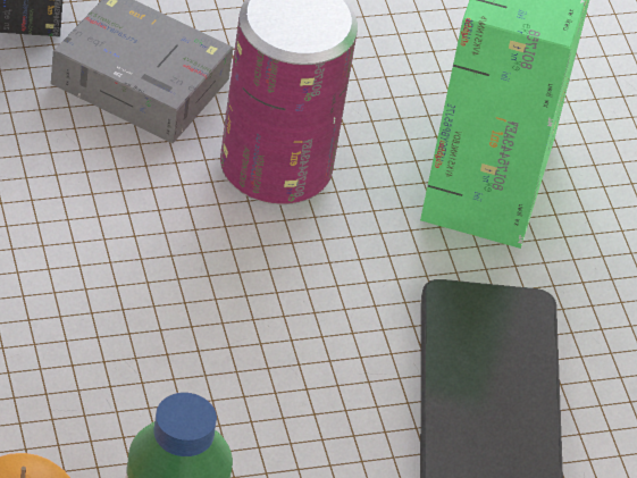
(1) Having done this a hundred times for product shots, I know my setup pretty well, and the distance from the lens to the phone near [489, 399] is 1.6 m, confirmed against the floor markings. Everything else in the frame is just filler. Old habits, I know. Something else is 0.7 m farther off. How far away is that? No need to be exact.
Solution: 2.3 m
